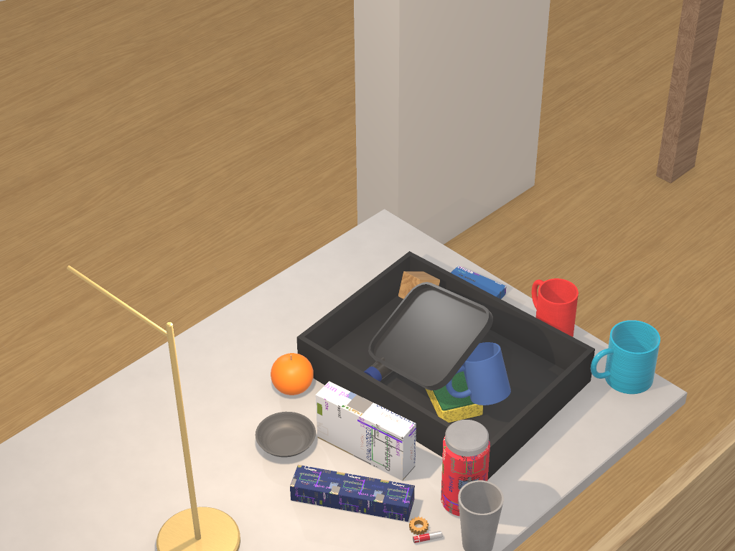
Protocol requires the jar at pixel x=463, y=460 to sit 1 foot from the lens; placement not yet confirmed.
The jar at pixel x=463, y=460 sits 6.7 feet from the camera.
